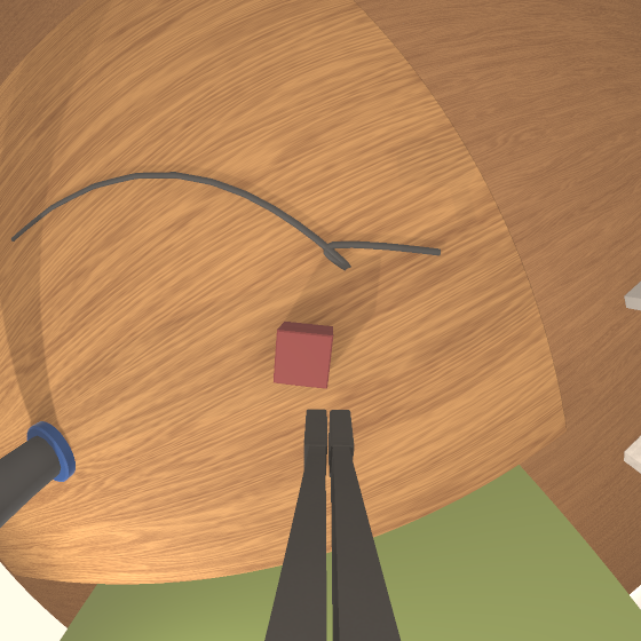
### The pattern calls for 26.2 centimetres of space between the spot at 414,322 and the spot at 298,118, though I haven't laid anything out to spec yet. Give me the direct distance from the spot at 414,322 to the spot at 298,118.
roughly 21.5 centimetres

